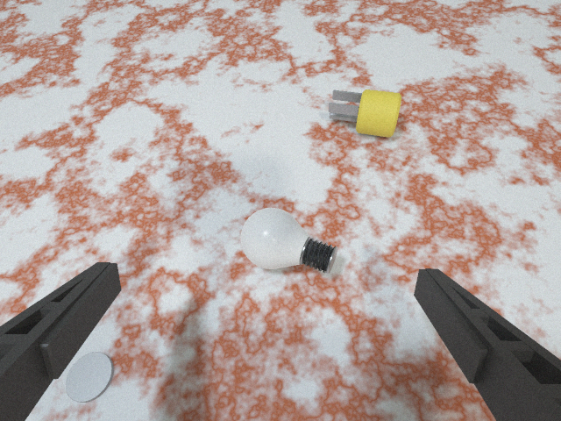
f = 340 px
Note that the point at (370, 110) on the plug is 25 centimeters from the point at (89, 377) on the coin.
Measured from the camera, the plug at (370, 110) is 25.8 centimeters away.
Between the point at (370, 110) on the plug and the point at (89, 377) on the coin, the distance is 25 centimeters.
